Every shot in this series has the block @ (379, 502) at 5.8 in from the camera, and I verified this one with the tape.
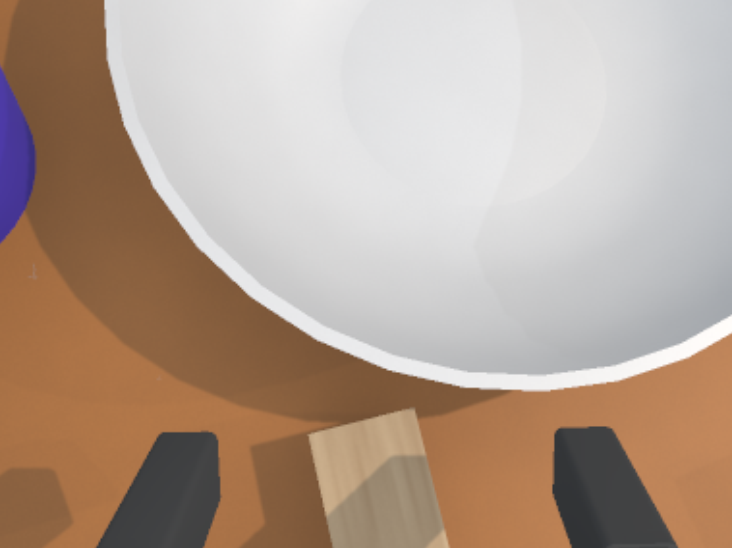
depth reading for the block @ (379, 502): 5.8 in
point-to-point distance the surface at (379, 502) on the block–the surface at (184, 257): 2.3 in
